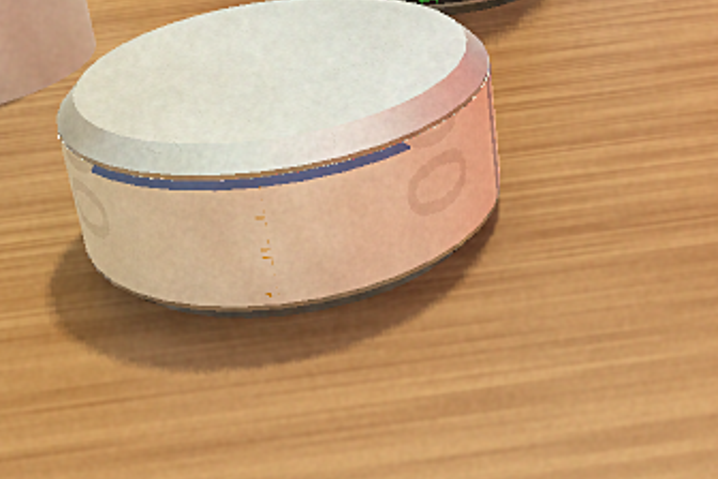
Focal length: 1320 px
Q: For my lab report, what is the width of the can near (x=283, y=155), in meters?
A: 0.079 metres
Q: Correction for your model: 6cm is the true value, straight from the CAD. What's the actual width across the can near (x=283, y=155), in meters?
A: 0.06 metres
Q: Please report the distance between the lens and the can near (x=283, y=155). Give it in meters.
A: 0.17 metres
